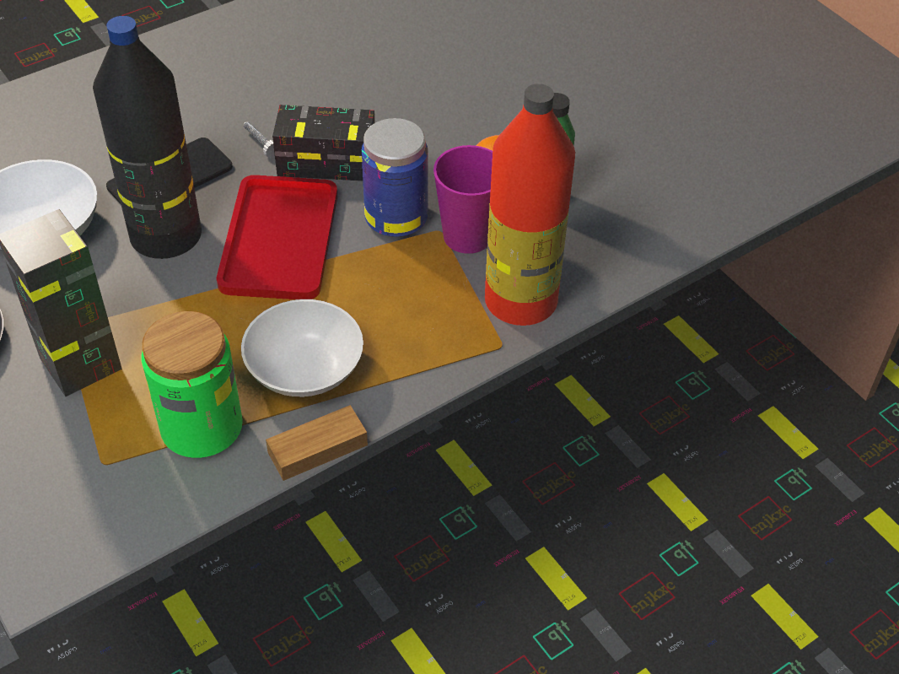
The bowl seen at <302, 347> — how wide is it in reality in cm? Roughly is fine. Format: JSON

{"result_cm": 13}

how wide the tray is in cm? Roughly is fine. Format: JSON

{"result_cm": 13}

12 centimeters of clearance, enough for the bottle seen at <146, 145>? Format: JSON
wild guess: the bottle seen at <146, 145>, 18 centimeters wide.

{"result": true}

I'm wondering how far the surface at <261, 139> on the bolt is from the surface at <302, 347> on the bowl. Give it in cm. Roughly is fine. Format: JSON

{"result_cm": 35}

